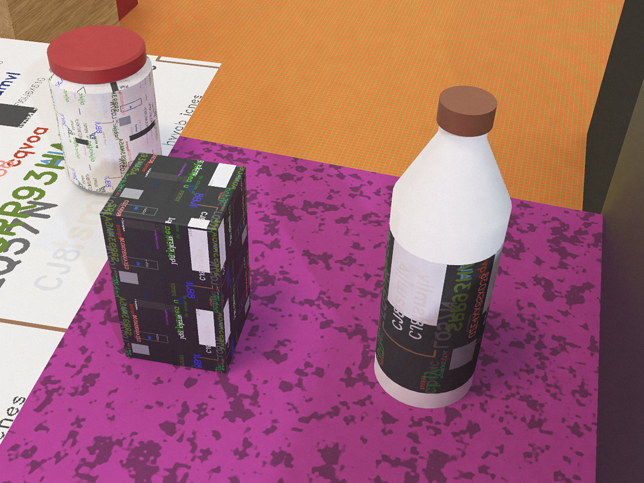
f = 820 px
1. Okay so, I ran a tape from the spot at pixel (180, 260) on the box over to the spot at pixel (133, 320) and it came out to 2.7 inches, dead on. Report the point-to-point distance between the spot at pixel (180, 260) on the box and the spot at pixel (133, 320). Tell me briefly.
Straight line: 2.7 inches.
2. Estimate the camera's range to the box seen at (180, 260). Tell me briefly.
The camera is 19 inches from the box seen at (180, 260).
